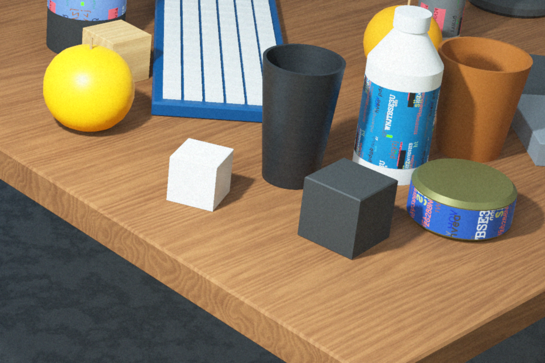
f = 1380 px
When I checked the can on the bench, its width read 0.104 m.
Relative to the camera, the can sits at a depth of 1.323 m.
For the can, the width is 0.104 m.
